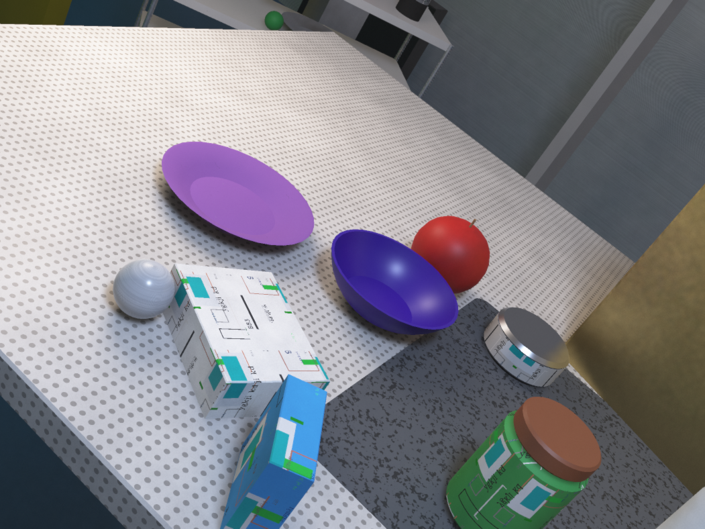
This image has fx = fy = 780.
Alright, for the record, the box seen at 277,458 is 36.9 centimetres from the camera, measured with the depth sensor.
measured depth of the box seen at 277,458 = 36.9 centimetres
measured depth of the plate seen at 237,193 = 66.5 centimetres
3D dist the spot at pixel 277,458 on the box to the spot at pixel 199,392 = 10.7 centimetres
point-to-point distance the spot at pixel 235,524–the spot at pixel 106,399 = 10.2 centimetres
